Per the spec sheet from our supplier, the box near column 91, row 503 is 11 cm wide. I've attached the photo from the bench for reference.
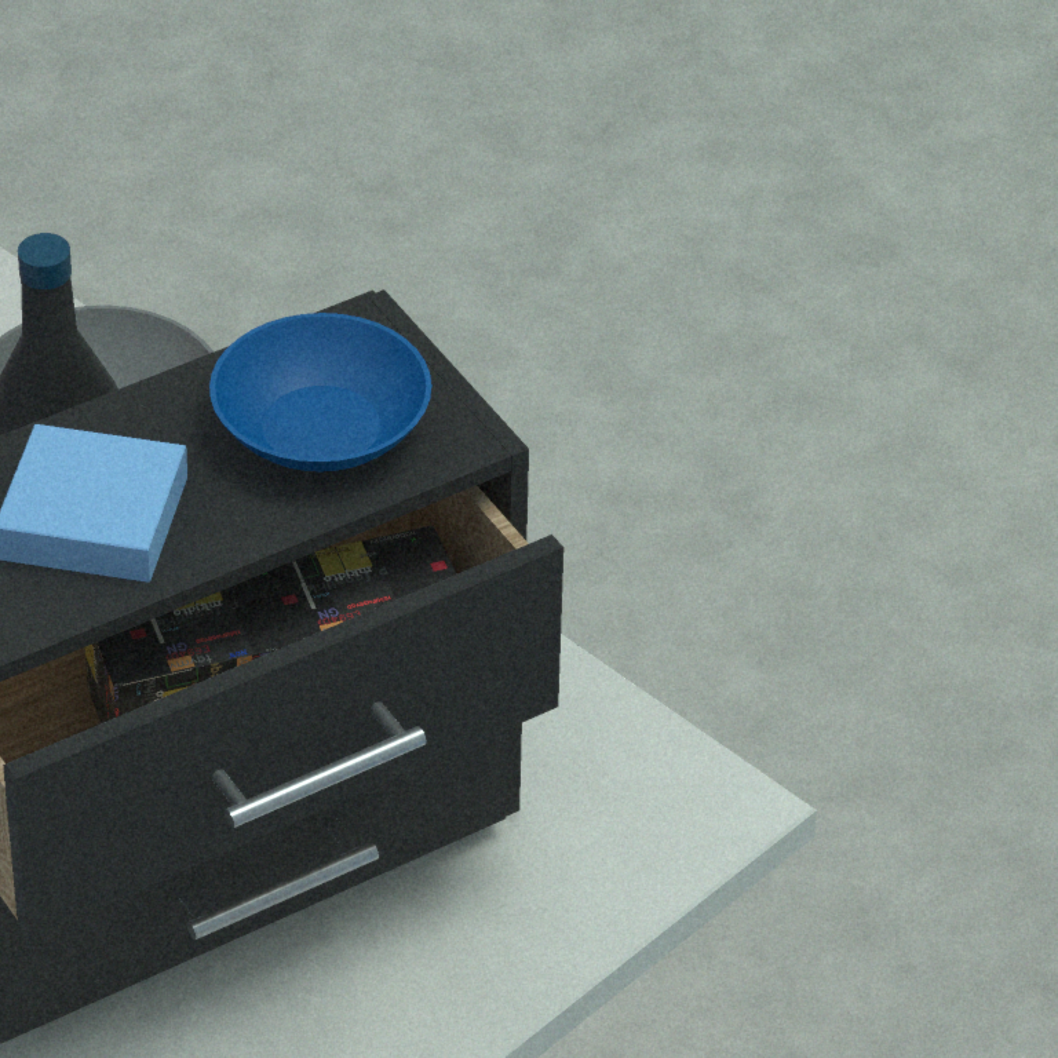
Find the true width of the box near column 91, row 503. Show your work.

Actual size = 11.0 cm, as given
No estimate is needed, so the answer is 11.0 cm.
